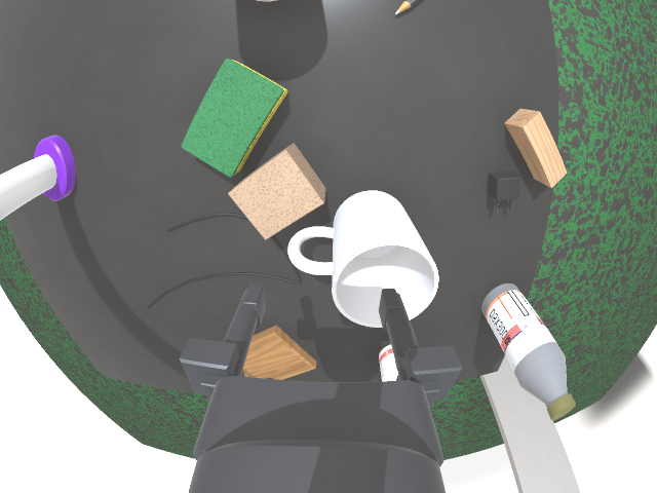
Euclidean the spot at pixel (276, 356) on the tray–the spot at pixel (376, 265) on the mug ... 21 centimeters
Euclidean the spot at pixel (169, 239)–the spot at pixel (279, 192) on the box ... 17 centimeters
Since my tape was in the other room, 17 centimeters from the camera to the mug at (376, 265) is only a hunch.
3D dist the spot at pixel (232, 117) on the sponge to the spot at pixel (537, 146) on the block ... 27 centimeters
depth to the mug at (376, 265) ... 28 centimeters
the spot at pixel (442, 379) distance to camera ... 9 centimeters
